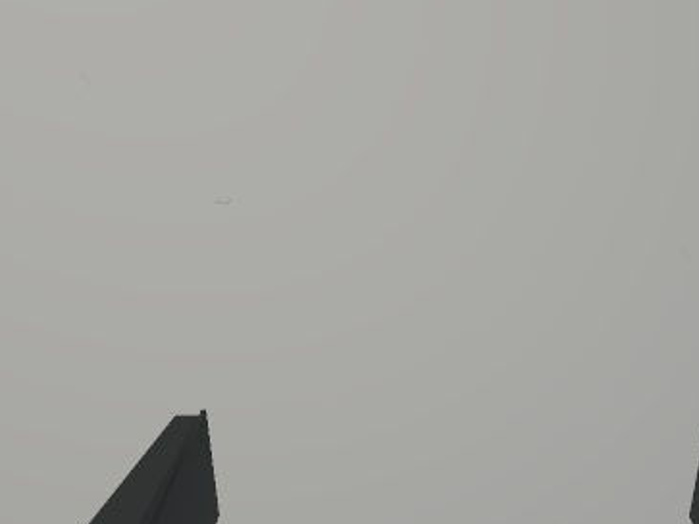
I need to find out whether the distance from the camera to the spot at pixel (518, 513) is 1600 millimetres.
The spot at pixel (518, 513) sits 280 millimetres from the camera.
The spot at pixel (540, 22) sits 261 millimetres from the camera.
